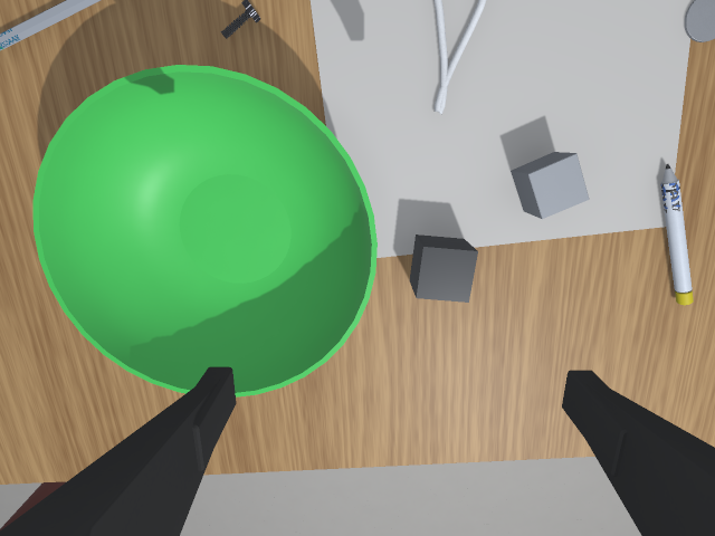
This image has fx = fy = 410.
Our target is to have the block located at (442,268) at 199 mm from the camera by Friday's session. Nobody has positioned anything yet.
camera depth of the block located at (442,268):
245 mm
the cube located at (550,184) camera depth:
235 mm
